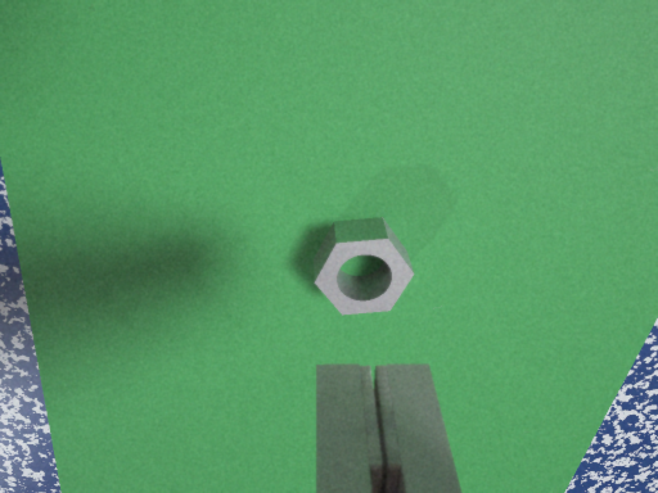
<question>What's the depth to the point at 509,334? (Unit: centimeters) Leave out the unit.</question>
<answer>19.4</answer>
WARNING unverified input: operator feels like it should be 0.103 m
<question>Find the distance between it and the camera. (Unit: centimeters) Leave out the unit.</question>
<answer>19.4</answer>
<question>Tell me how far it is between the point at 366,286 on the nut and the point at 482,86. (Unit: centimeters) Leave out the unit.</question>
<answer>6.8</answer>
